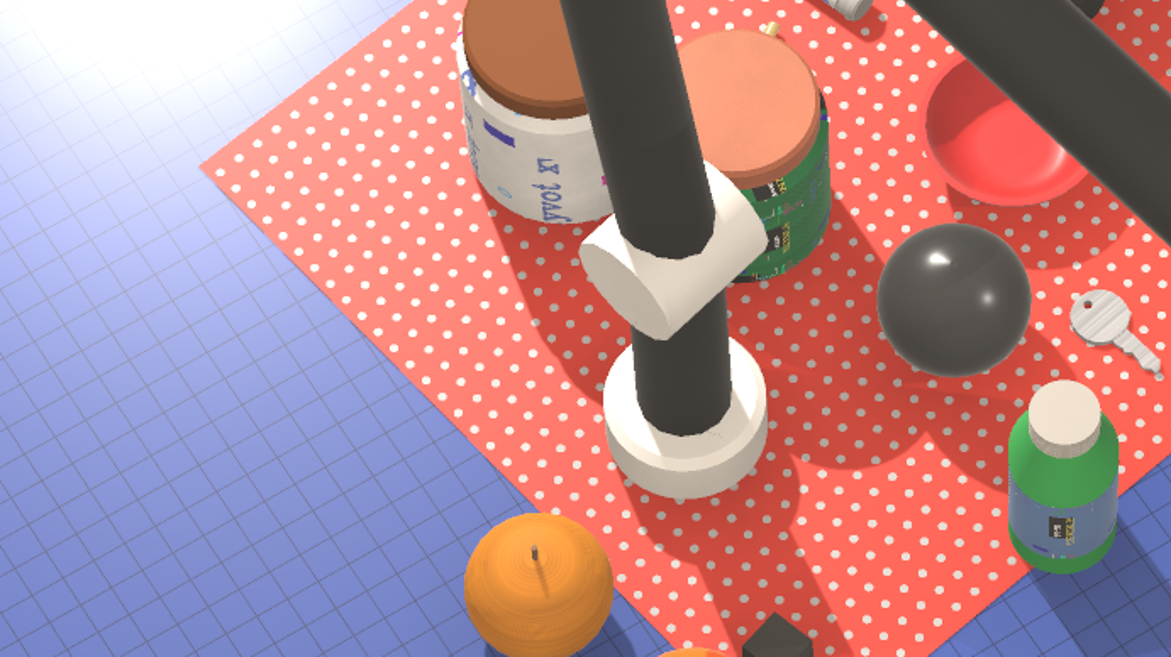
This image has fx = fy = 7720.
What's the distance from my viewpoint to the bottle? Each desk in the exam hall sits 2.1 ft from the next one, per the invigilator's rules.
Roughly 10.6 ft
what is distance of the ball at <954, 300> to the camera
Roughly 10.8 ft
